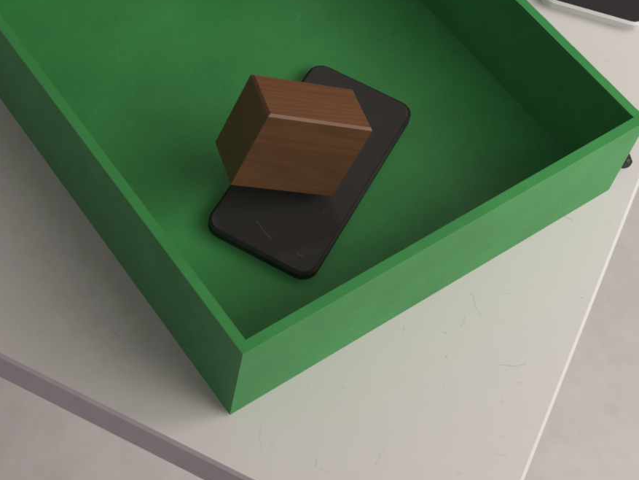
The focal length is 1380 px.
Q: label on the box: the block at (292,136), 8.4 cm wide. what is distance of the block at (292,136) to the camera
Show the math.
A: Real span ~ 8.4 cm (as stated)
Opposite edges: (224, 126), (361, 147)
Span in pixels = sqrt((361 - 224)**2 + (147 - 126)**2) = 139 px
Distance = focal length * real span / span in pixels = 1380 * 8.4 / 139 = 83.4 cm
